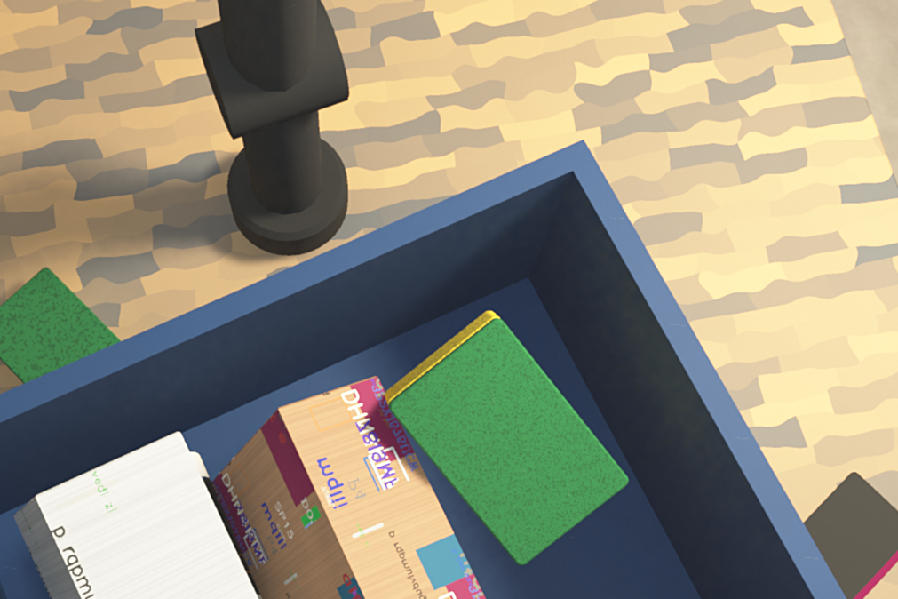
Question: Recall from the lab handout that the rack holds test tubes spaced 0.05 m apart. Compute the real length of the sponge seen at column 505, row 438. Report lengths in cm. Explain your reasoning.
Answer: Distance ≈ 59.6 cm
Edge pixels: (435, 352), (574, 525)
Size in pixels = √((574 - 435)² + (525 - 352)²) = 222 px
Focal length ≈ 1220 px
Actual size = distance · size in pixels / focal length = 59.6 · 222 / 1220 = 10.8 cm
